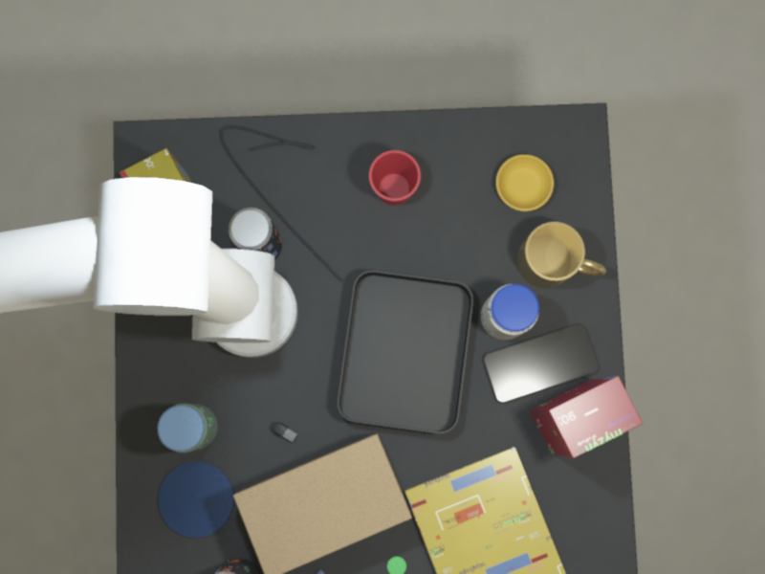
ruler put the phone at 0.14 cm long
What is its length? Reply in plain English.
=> That 0.14 cm doesn't fit this picture. I'd estimate 0.14 meters.
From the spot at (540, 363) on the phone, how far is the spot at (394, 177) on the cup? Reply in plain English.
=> Around 0.32 meters.
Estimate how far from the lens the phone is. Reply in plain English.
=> 1.36 meters from the camera.
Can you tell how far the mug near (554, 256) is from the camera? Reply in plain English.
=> That's 1.38 meters.
